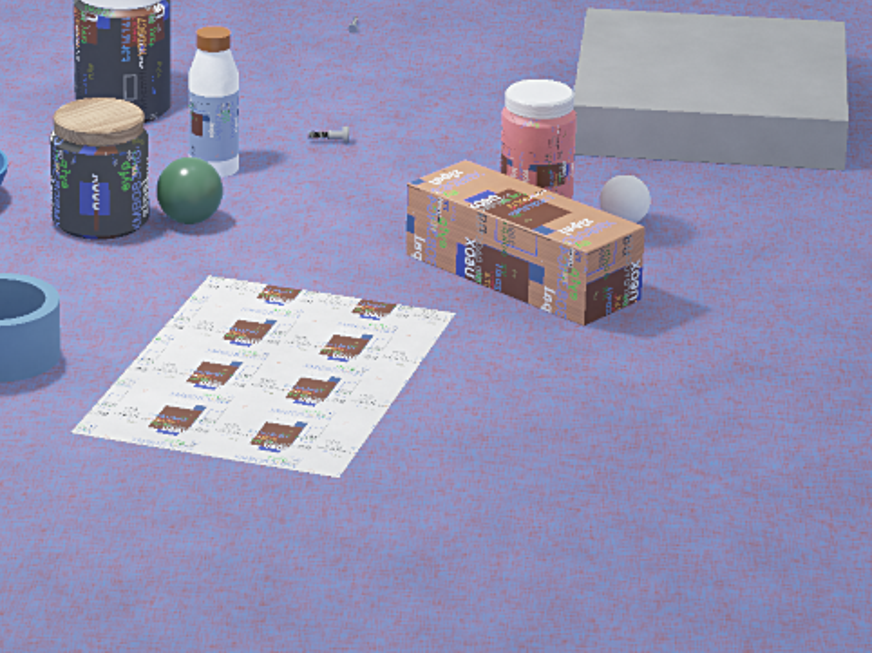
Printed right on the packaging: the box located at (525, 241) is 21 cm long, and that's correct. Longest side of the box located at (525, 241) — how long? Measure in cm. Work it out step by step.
Actual size = 21.0 cm (as stated)
There's nothing to calculate: the length is 21.0 cm.
